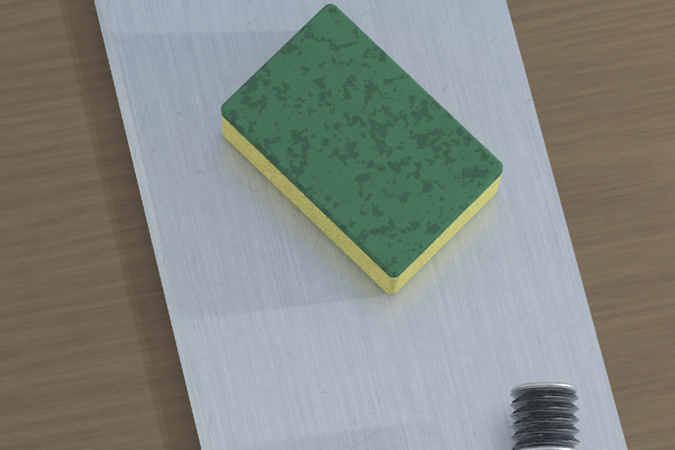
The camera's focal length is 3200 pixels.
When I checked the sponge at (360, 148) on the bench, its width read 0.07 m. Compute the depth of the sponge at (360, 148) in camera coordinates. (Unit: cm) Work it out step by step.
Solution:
Actual size = 7.0 cm (given)
Edges: (300, 209), (419, 85)
Size in the image = sqrt((419 - 300)**2 + (209 - 85)**2) = 172 px
Distance from the camera = focal length * actual size / size in the image = 3200 * 7.0 / 172 = 130.2 cm
